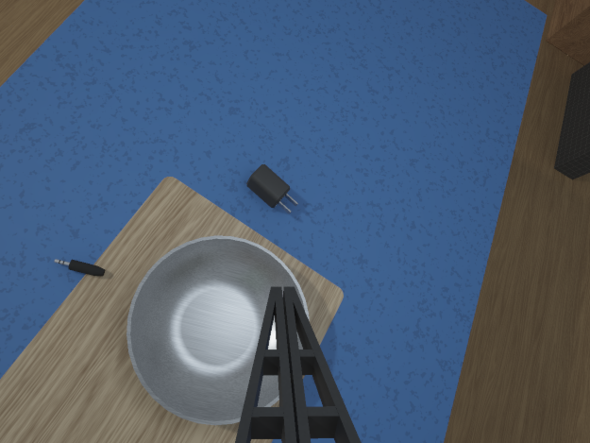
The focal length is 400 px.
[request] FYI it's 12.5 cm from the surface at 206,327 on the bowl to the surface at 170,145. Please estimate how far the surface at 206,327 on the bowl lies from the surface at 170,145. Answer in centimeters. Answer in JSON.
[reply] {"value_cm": 12.5}
